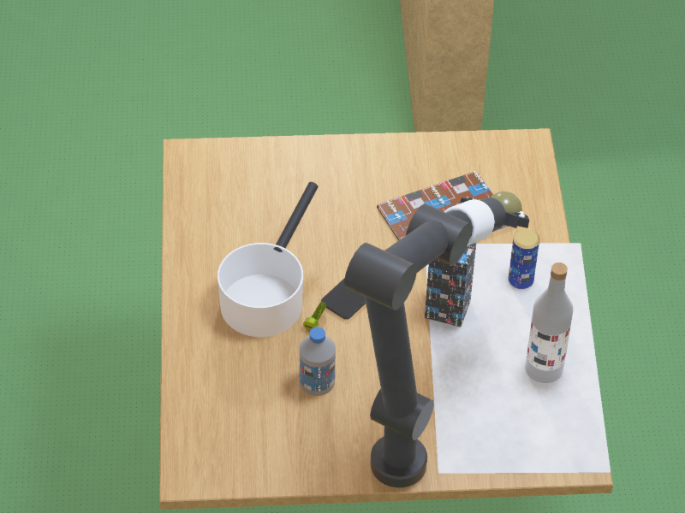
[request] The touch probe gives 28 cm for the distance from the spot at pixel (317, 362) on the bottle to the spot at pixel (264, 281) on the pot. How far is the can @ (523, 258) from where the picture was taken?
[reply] 333 cm
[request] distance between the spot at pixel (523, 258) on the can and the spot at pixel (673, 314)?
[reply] 108 cm
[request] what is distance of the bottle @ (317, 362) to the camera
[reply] 317 cm
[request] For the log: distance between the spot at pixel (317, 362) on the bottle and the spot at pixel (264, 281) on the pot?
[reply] 28 cm
